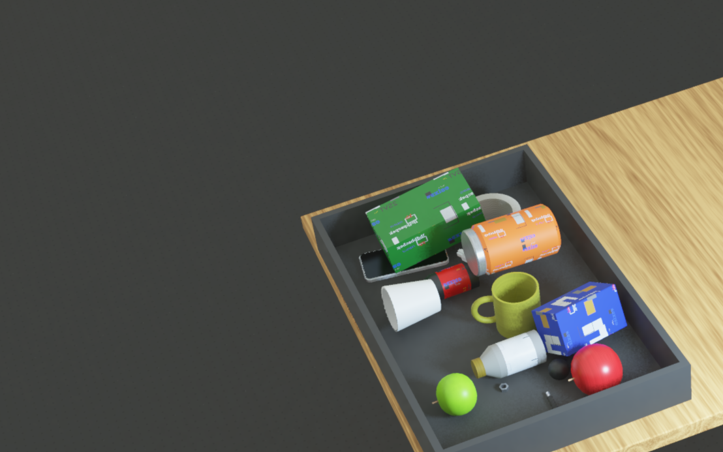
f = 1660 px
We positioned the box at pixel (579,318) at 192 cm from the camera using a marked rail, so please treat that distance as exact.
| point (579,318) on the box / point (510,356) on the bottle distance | 9 cm |
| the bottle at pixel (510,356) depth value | 193 cm |
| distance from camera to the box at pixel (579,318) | 192 cm |
